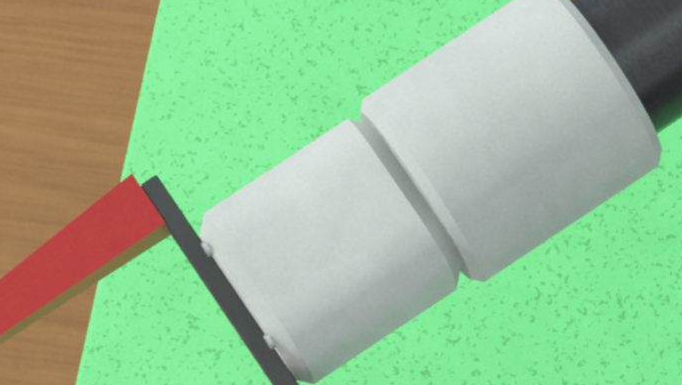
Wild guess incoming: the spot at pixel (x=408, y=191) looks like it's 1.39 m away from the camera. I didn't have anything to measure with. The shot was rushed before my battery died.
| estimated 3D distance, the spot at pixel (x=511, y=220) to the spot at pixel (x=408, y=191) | 0.03 m |
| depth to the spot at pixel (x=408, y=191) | 1.61 m |
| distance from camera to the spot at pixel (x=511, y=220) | 1.61 m |
